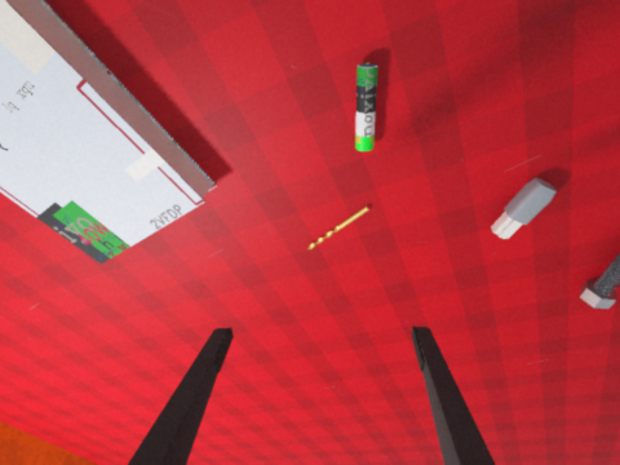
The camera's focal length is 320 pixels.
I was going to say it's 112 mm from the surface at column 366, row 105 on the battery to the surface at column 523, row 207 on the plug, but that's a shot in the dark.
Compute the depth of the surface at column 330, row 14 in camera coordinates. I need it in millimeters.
153
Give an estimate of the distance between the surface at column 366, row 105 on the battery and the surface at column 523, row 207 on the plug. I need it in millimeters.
115
